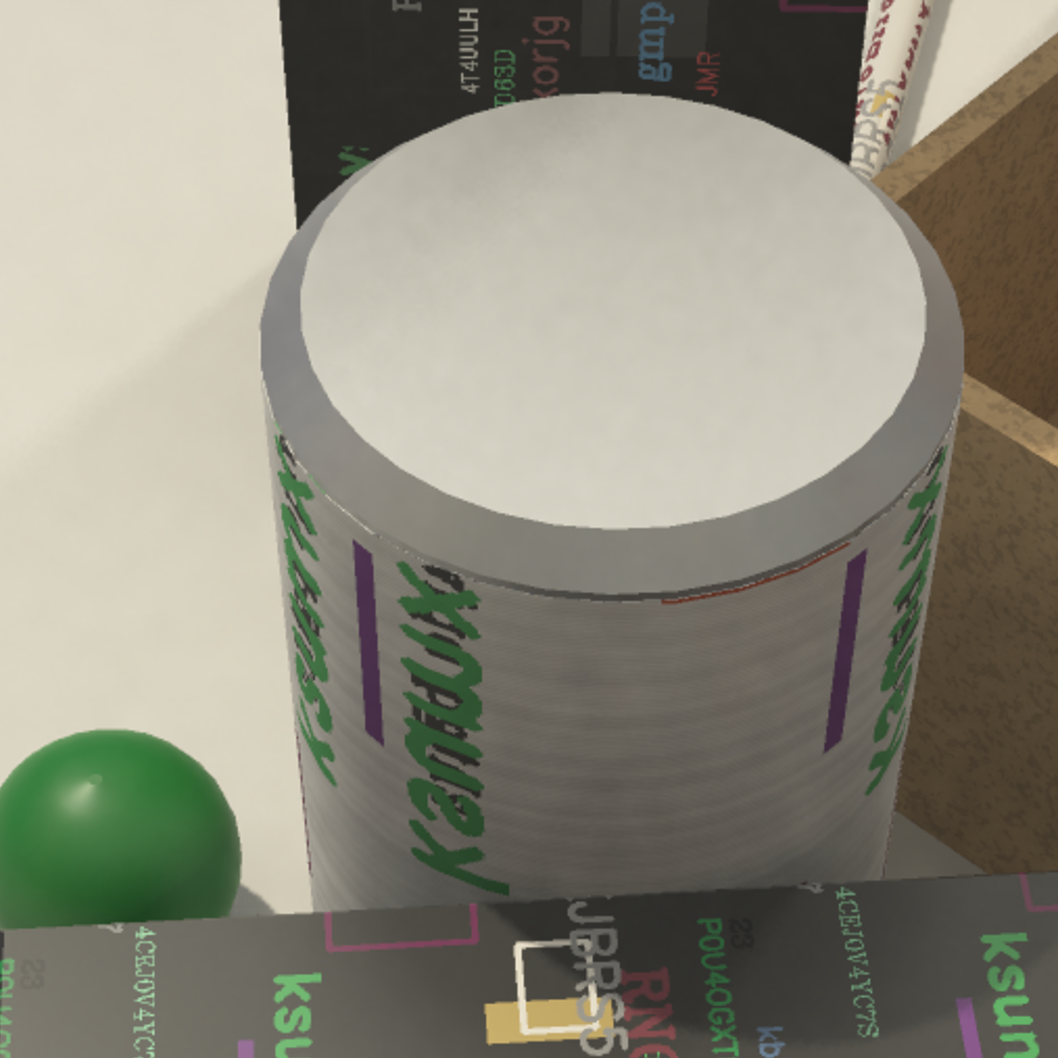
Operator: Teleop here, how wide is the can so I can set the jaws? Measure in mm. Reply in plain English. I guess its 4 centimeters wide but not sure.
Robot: Roughly 63 millimetres.
